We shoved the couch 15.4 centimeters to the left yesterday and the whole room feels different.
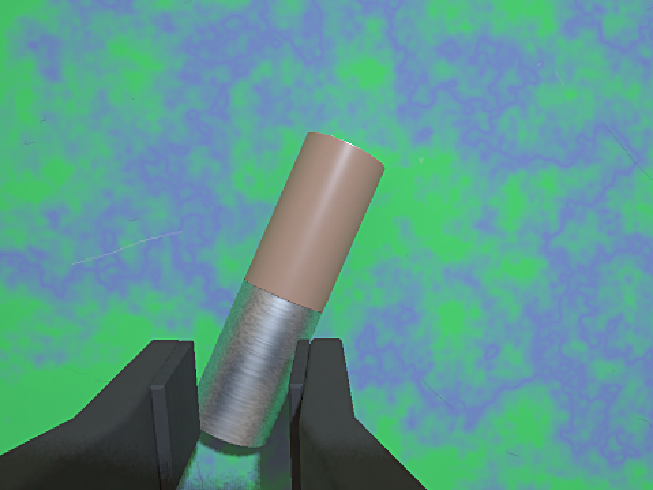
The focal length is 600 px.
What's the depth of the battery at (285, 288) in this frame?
12.1 centimeters
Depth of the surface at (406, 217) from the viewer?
14.1 centimeters
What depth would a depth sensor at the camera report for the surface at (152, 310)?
13.8 centimeters
